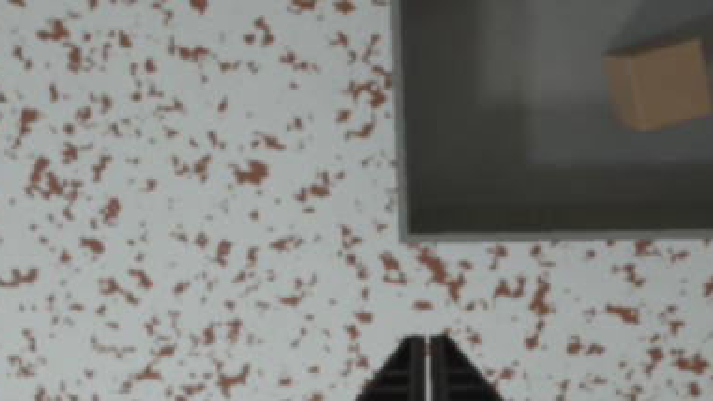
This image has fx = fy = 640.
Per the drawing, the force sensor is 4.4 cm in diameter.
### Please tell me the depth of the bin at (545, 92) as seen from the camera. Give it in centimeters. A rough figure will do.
33

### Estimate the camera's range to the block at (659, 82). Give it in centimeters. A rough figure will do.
27

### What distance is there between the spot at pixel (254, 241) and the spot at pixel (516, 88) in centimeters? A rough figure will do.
17

